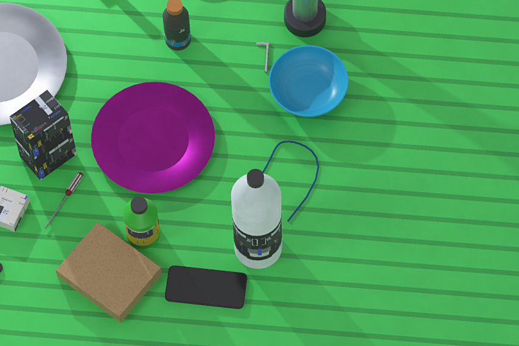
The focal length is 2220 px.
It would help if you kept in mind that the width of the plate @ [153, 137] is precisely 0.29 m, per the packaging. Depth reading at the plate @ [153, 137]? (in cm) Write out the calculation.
True size = 29.0 cm, as given
Opposite edges: (90, 137), (214, 137)
Size in pixels = 214 - 90 = 124 px
Depth = focal length · true size / size in pixels = 2220 · 29.0 / 124 = 519.2 cm
